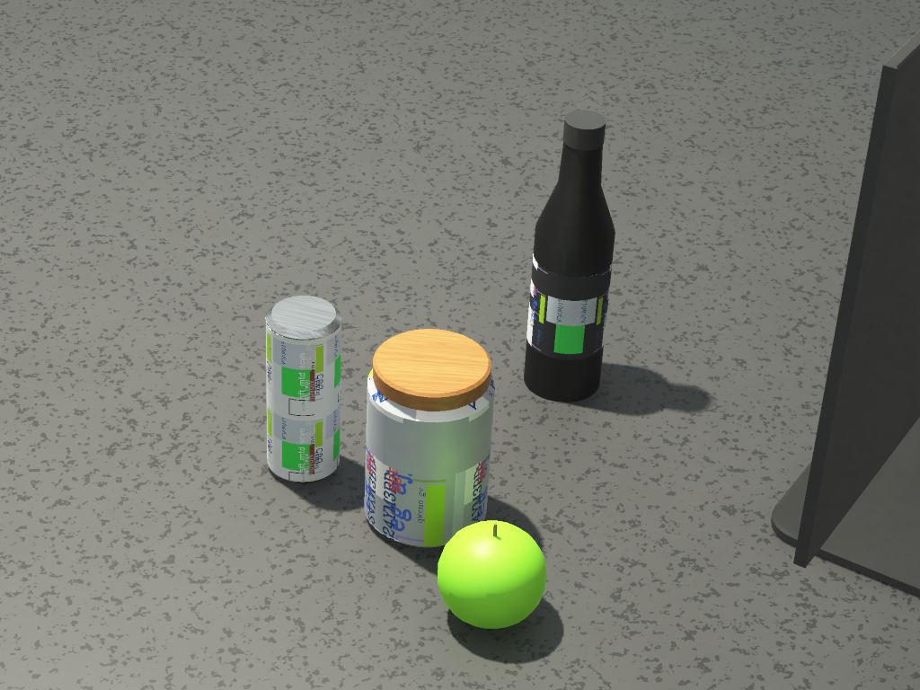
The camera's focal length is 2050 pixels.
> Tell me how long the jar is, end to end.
0.15m
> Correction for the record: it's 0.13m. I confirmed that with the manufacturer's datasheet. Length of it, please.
0.13m
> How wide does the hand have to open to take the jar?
0.07m
